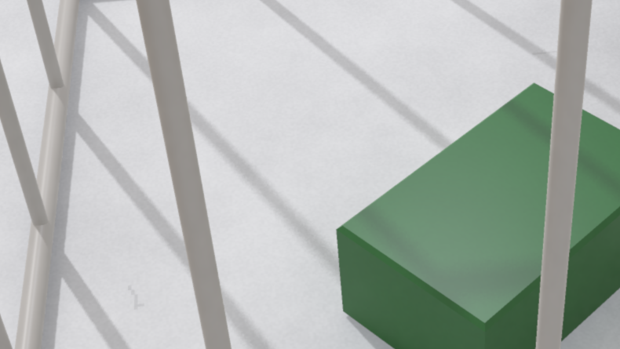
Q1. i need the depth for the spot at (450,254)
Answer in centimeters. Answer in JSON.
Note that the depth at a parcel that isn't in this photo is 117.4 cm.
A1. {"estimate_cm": 24.7}

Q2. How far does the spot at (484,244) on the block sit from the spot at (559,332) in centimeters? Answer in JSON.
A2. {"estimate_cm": 7}

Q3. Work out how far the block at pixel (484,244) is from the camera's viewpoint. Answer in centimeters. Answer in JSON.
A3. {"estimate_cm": 24.8}

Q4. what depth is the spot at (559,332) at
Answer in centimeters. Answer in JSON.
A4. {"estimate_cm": 17.9}

